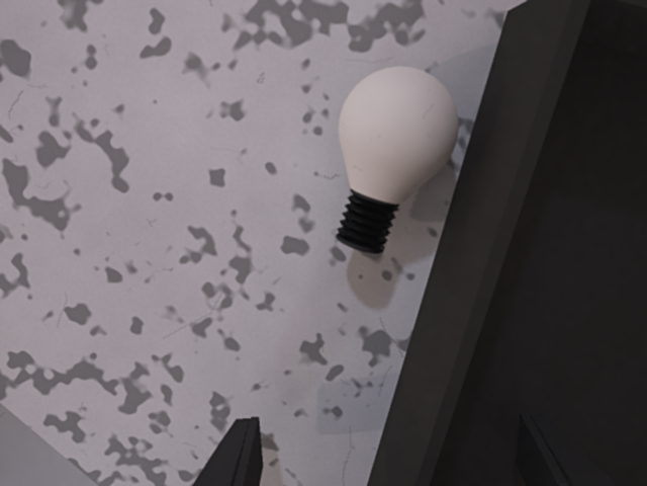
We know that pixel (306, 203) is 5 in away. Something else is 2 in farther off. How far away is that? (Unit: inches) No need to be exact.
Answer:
7 in
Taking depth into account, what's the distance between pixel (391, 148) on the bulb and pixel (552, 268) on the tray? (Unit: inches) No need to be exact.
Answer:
2 in
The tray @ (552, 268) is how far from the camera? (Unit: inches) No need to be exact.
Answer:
5 in
